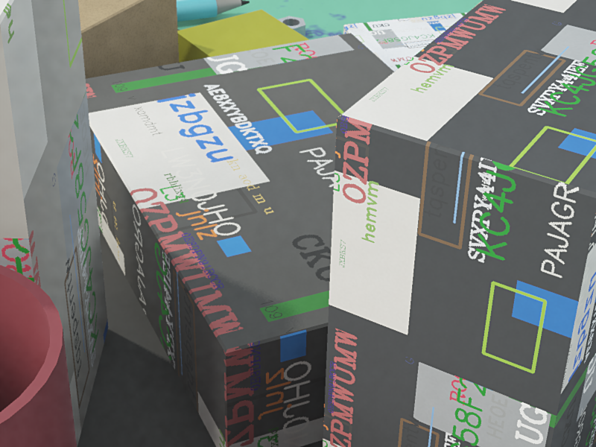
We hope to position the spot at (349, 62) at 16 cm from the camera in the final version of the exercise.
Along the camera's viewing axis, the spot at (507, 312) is 26.3 cm out.
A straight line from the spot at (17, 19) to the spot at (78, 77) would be 8.2 cm long.
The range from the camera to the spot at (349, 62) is 55.1 cm.
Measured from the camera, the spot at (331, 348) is 30 cm away.
